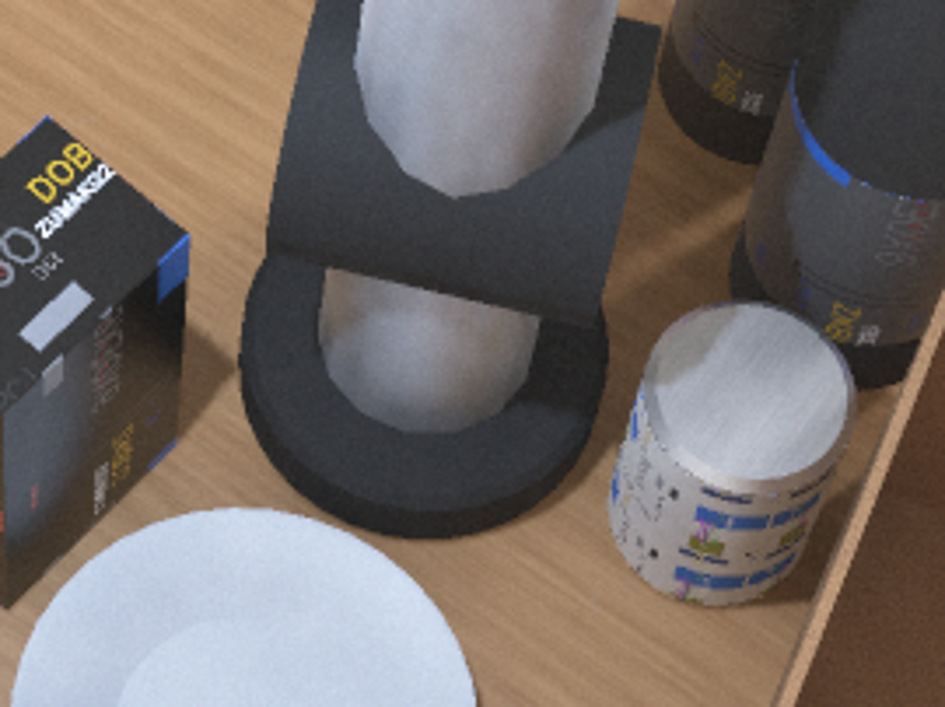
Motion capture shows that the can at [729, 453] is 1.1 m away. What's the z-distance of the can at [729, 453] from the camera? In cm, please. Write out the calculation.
Distance from the camera ≈ 110.0 cm (as stated)
So the depth is 110.0 cm.
